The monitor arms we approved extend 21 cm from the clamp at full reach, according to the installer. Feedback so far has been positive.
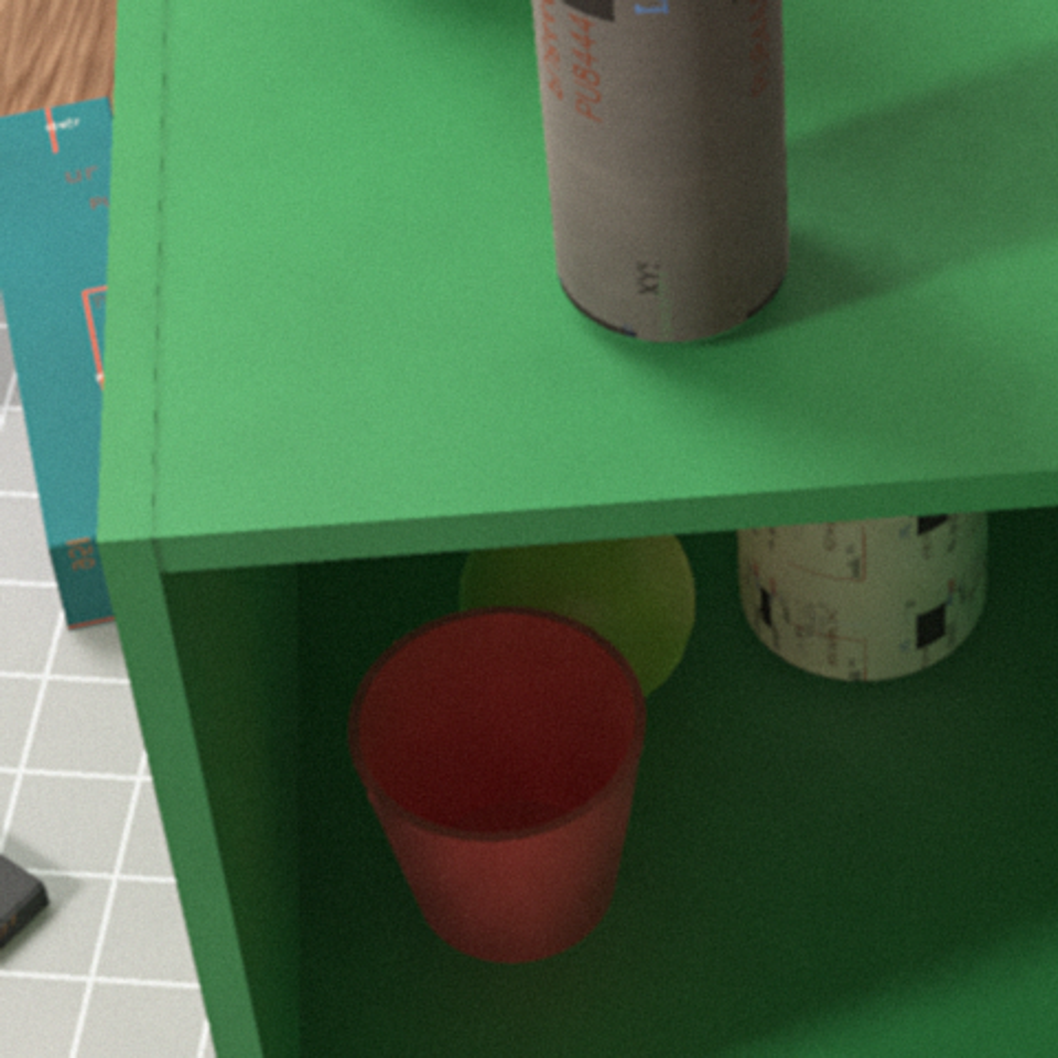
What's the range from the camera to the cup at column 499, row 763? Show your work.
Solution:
True size ≈ 7.7 cm
Edge pixels: (389, 835), (645, 717)
Apparent size = √((645 - 389)² + (835 - 717)²) = 282 px
Focal length ≈ 4060 px
Distance = focal length × true size / apparent size = 4060 × 7.7 / 282 = 110.9 cm
